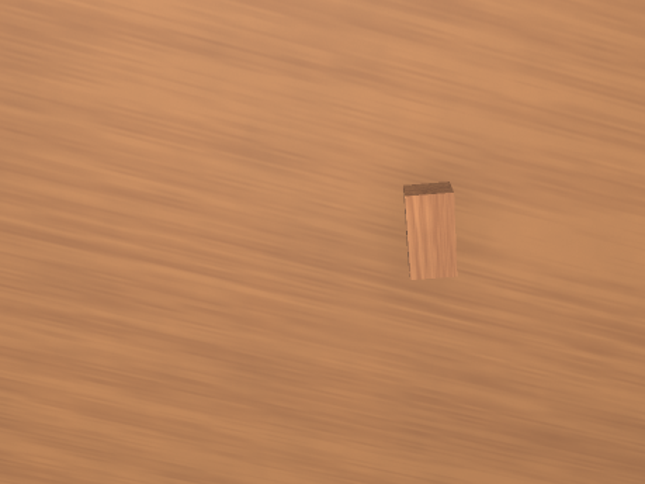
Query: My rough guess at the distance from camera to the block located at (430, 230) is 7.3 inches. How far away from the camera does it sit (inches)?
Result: 15
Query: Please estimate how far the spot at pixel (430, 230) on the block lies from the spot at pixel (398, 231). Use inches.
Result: 1.3
